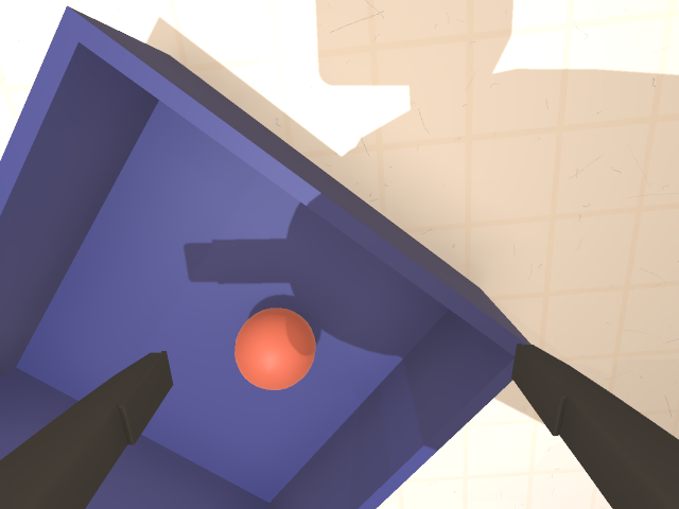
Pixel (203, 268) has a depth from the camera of 189 mm.
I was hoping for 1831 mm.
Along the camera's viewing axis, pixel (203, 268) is 189 mm out.
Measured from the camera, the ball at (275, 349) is 161 mm away.
